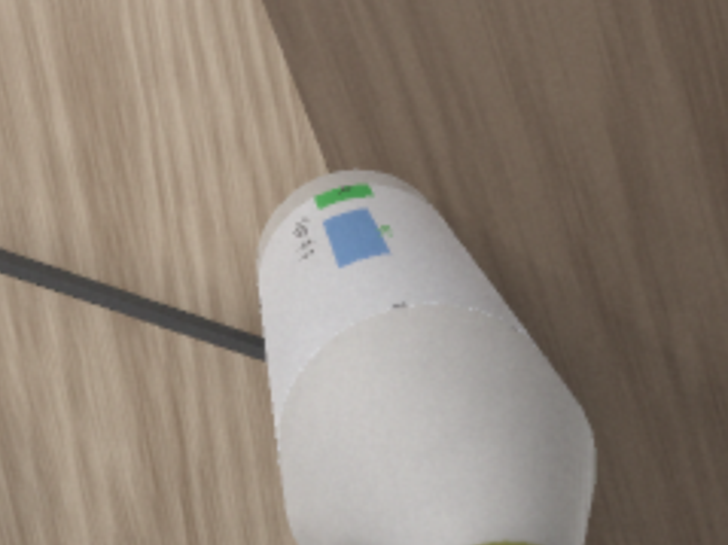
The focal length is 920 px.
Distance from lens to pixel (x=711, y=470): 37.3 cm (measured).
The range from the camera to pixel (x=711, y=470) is 37.3 cm.
